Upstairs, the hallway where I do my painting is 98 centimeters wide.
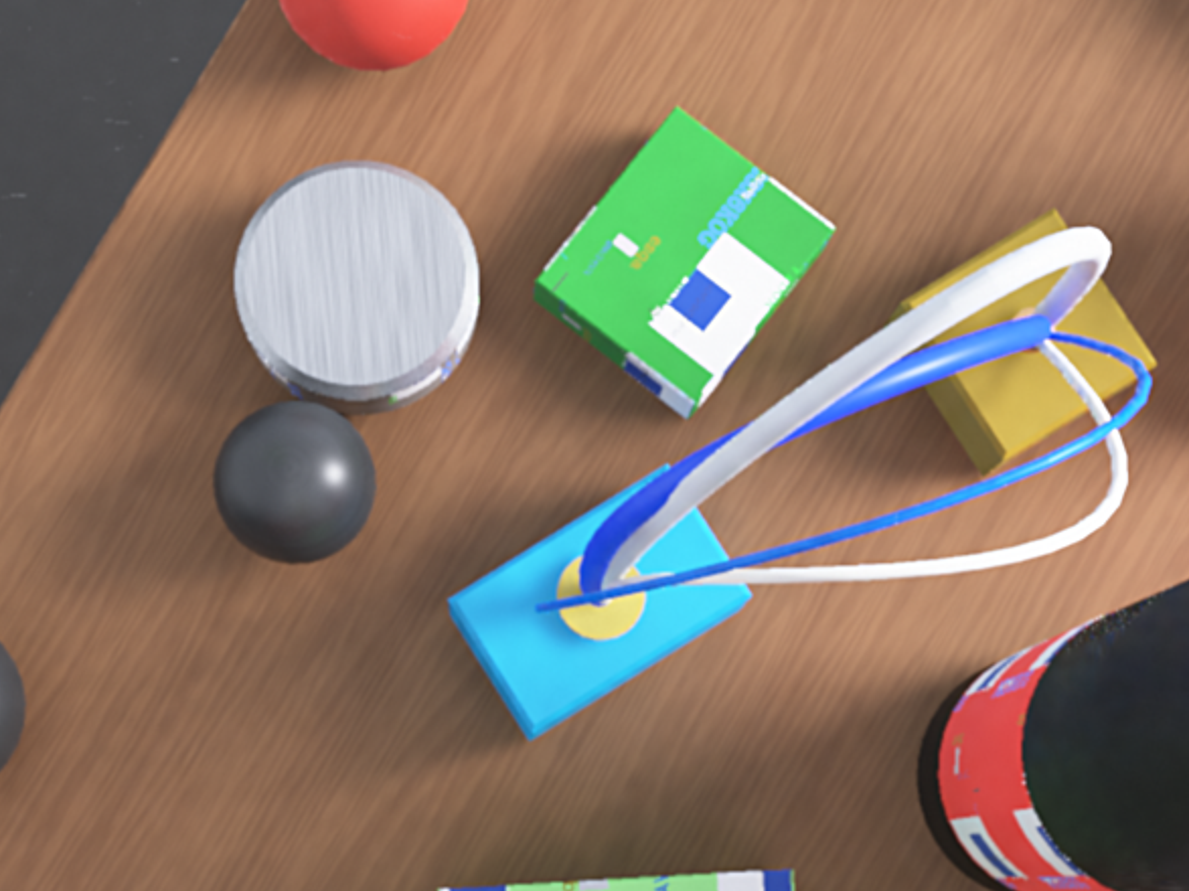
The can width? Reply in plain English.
The span of the can from edge to edge is 8.4 centimeters.
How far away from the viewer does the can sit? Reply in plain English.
The distance from the camera to the can is 77.9 centimeters.
